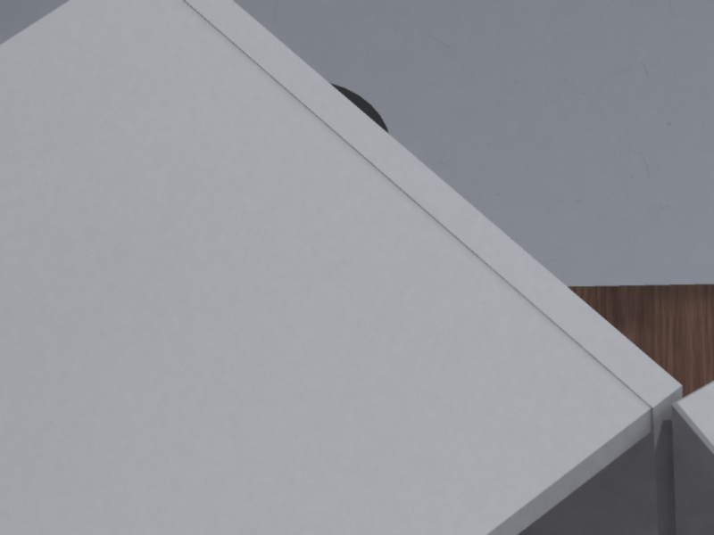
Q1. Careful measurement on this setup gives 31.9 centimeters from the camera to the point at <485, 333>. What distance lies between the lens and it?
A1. 31.9 centimeters

